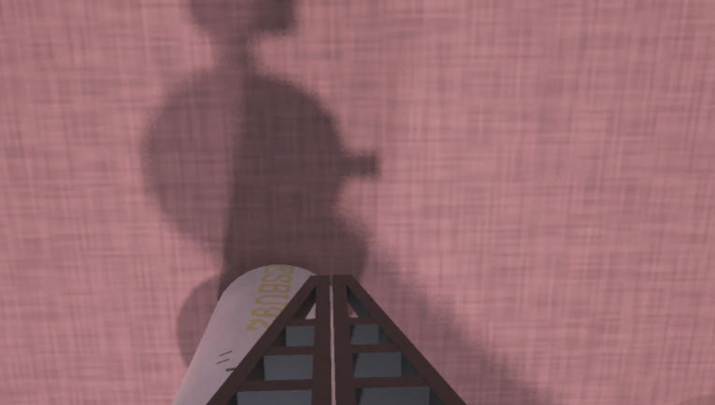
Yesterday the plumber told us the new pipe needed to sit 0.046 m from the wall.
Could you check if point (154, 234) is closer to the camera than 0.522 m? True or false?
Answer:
true
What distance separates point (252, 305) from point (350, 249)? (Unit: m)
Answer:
About 0.063 m apart.
